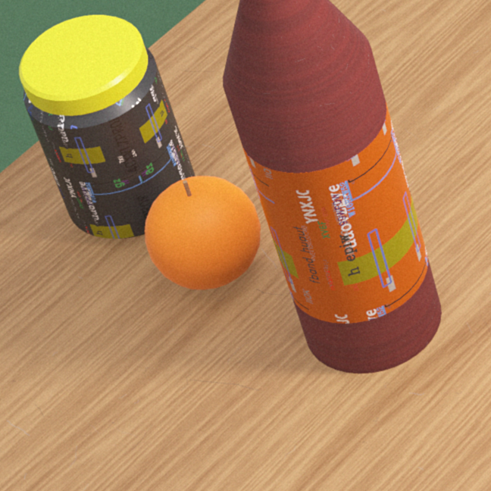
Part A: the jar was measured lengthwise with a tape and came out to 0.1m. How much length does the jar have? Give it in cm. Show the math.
Actual size = 10.0 cm (from the question)
There's nothing to calculate: the length is 10.0 cm.
